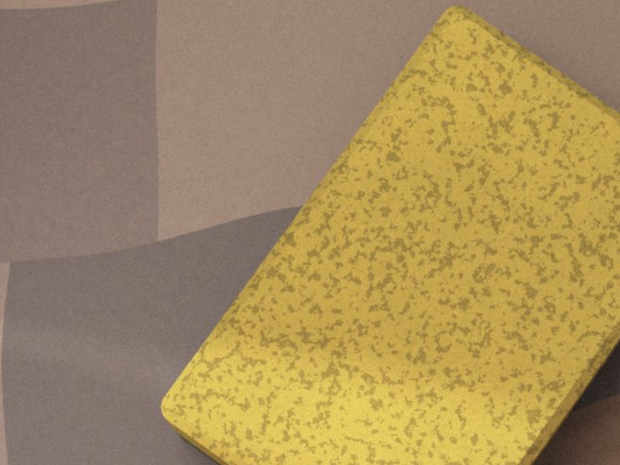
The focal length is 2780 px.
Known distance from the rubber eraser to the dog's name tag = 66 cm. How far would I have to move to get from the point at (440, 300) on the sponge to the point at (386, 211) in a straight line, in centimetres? 2
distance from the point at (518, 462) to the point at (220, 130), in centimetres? 10
